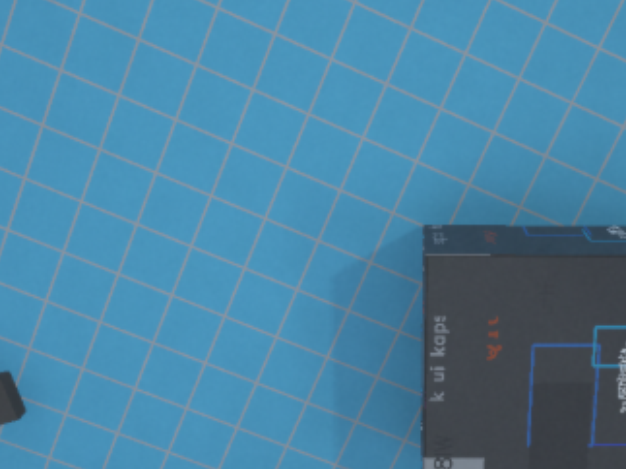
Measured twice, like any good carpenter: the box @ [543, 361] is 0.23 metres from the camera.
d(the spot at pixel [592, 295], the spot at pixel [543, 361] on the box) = 0.022 metres.
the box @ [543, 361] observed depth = 0.23 metres.
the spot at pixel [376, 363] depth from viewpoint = 0.266 metres.
